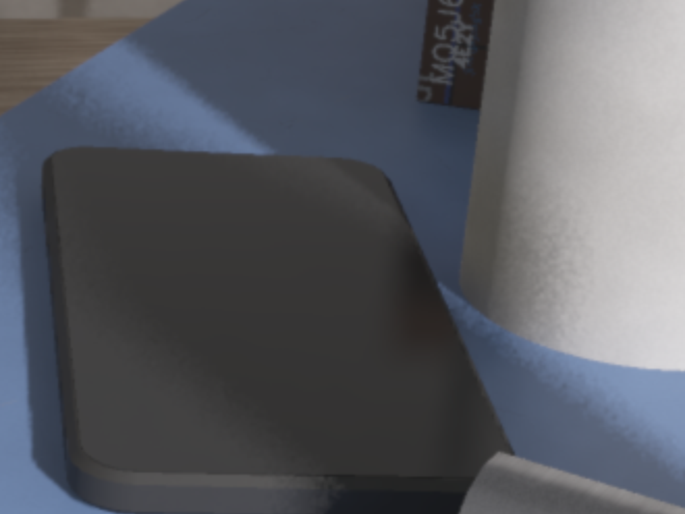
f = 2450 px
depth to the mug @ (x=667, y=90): 45.9 cm.
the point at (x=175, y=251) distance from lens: 49 cm.
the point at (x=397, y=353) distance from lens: 45.4 cm.
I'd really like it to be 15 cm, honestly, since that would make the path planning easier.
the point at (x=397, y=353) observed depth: 45.4 cm.
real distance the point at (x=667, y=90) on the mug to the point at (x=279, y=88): 18 cm.
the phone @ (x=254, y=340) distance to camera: 45.3 cm.
